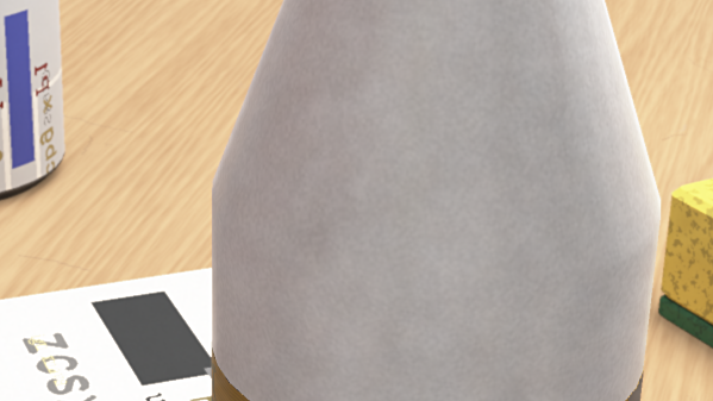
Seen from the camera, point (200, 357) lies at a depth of 46.3 cm.
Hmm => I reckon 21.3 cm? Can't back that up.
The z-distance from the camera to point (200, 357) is 46.3 cm.
